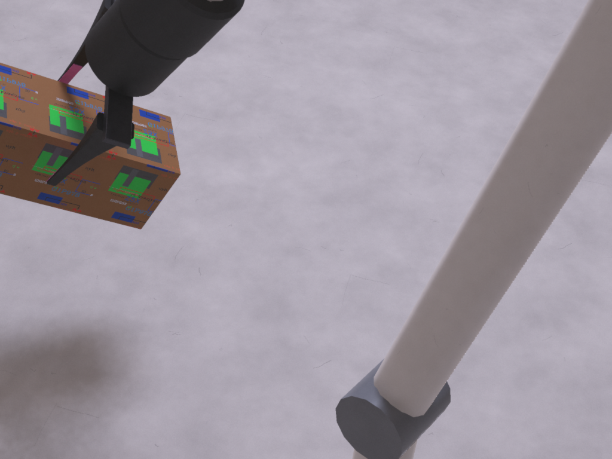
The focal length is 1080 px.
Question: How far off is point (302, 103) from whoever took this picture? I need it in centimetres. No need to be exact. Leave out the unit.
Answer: 135

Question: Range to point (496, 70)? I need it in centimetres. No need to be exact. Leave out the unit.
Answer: 145

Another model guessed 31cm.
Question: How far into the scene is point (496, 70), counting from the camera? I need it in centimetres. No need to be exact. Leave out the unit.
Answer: 145

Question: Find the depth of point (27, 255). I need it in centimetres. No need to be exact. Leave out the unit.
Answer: 110

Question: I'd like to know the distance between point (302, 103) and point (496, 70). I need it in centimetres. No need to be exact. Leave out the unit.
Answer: 28

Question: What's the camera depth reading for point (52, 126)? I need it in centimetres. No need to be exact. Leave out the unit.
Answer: 84

